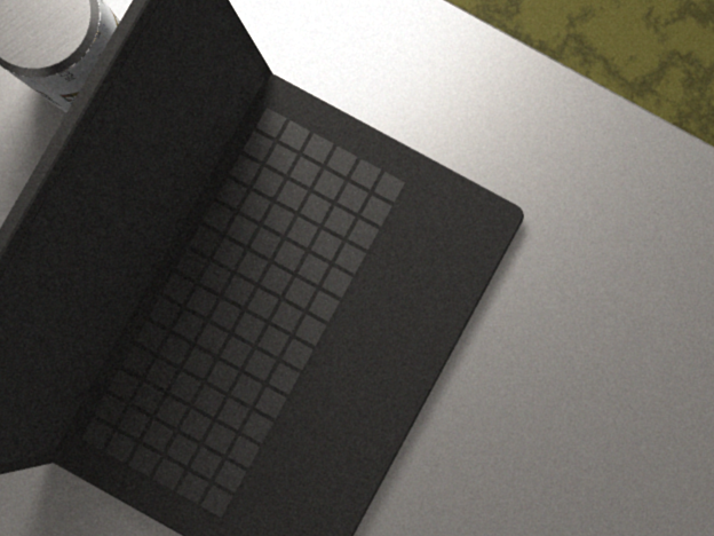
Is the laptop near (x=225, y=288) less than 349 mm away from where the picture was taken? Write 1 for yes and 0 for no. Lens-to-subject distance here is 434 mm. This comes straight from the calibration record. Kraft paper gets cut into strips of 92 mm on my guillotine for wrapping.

0

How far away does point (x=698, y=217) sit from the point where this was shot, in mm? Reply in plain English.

447 mm.

